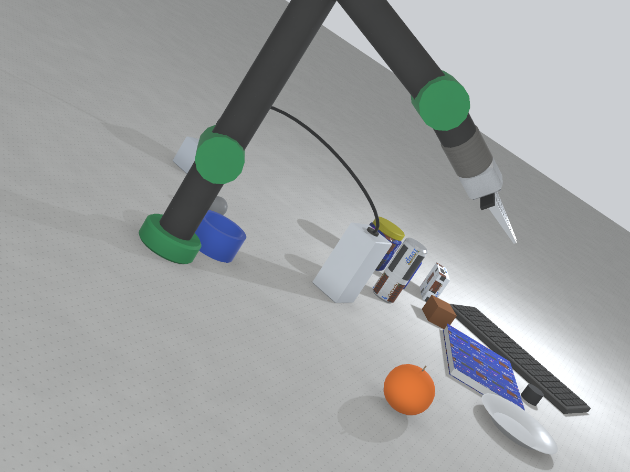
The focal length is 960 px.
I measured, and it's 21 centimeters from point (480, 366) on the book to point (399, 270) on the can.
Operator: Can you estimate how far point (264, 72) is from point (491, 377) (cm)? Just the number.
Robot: 67
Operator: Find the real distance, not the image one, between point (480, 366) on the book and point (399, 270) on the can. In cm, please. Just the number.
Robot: 21
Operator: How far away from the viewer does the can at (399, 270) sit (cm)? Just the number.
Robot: 164
